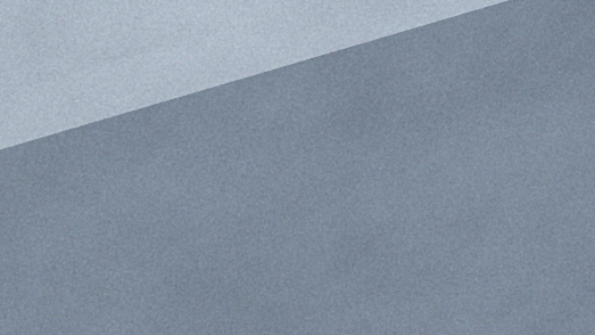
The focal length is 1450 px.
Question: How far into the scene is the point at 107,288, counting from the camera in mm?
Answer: Approx. 339 millimetres

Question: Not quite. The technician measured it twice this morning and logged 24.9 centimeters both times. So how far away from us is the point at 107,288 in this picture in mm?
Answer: 249 millimetres

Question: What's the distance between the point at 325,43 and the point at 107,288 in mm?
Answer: Approx. 57 millimetres

